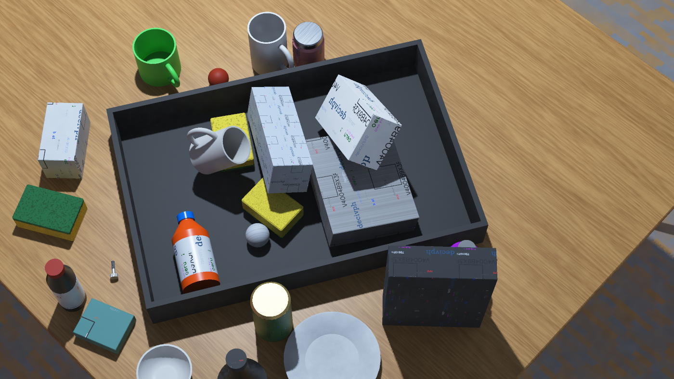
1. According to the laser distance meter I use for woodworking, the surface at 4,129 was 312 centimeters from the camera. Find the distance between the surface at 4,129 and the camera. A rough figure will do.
312 centimeters
